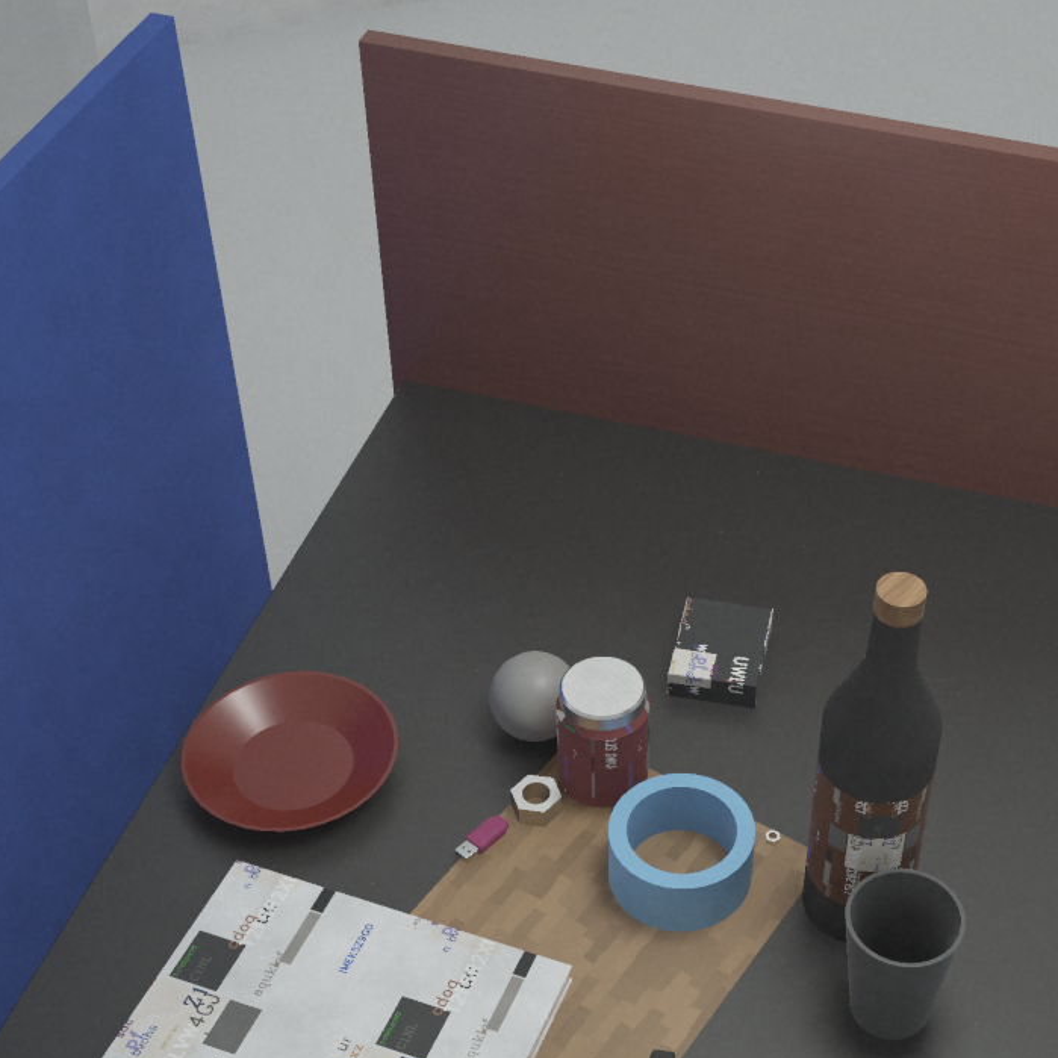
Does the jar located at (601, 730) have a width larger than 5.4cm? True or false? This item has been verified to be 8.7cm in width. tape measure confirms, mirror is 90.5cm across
True
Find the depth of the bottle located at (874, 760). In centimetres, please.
That's 161.7cm.
